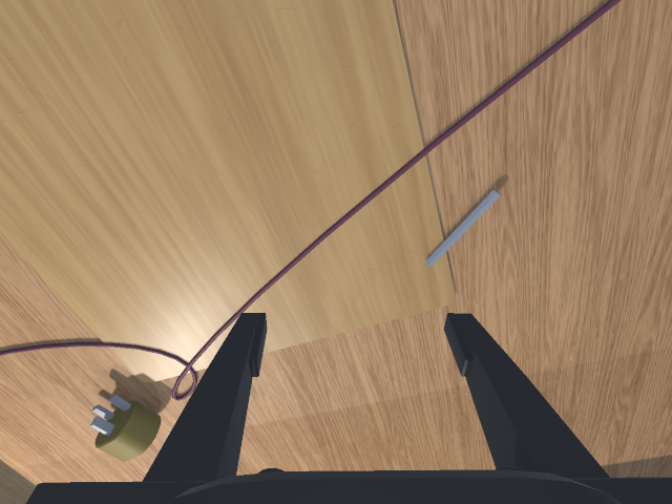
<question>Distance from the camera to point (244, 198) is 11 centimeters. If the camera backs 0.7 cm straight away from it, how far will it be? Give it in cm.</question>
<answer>11.7 cm</answer>
